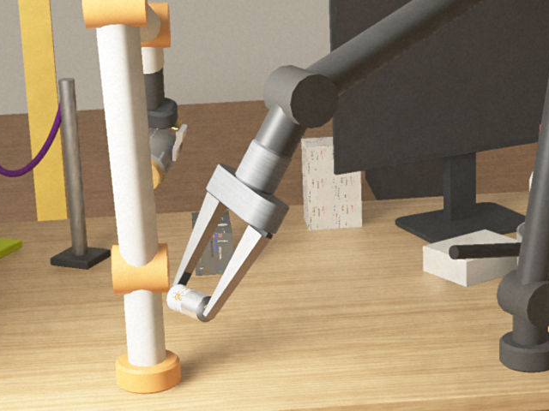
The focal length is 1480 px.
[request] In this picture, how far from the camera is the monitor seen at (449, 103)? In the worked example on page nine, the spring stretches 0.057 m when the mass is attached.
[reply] ~2.62 m
